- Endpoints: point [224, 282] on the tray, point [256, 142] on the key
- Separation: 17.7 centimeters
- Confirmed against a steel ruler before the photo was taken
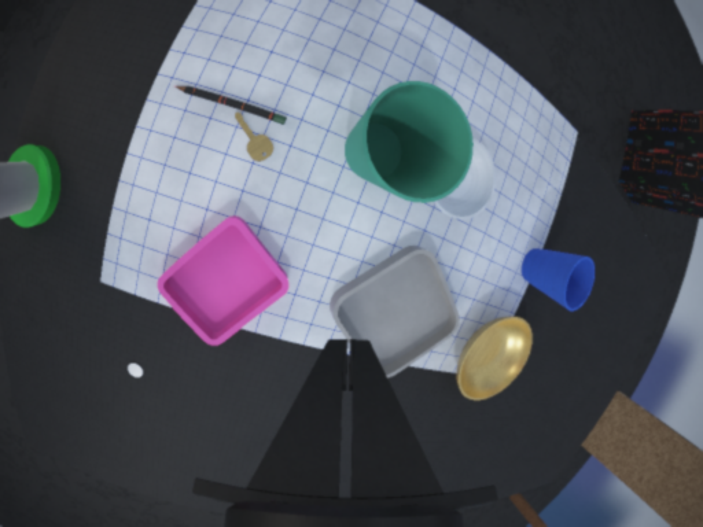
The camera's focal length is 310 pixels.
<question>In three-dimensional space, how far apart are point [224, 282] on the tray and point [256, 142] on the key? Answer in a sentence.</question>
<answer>The vector from point [224, 282] on the tray to point [256, 142] on the key has a length of 17.7 centimeters.</answer>
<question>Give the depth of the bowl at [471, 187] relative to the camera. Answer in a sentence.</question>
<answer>In camera coordinates, the bowl at [471, 187] has a depth of 42 centimeters.</answer>
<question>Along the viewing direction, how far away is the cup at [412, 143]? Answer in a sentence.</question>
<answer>Measured from the camera, the cup at [412, 143] is 35.4 centimeters away.</answer>
